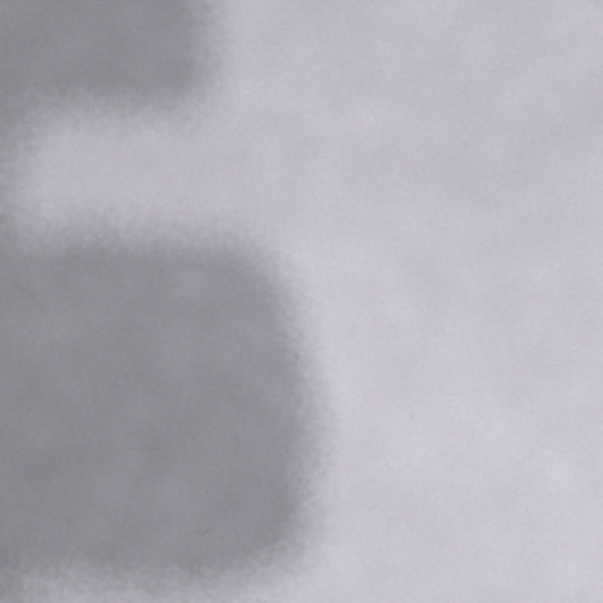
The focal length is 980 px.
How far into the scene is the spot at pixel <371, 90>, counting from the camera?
About 0.272 meters from the camera.
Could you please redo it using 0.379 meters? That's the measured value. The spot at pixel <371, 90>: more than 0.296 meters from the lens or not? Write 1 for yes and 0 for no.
1
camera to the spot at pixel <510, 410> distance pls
It's 0.311 meters away.
